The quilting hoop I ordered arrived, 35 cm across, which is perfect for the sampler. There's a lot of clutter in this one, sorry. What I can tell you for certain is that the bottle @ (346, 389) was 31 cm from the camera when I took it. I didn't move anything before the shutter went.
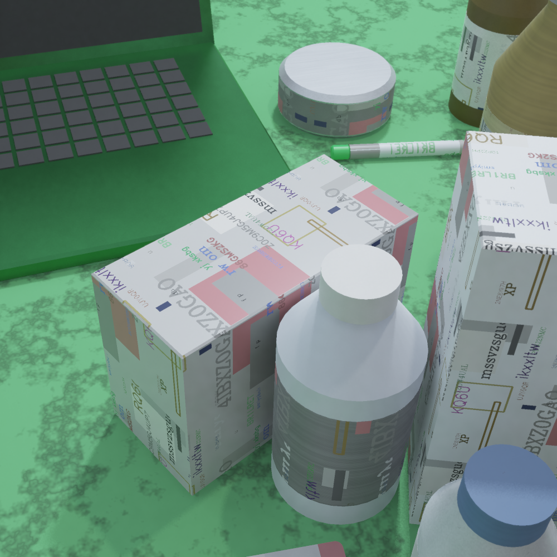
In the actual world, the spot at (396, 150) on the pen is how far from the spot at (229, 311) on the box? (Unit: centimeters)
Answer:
28.3 centimetres
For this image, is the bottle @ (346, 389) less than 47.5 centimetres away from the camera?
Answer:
yes
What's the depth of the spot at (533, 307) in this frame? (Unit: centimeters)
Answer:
27.4 centimetres
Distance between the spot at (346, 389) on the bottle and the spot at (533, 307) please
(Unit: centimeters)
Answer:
7.6 centimetres
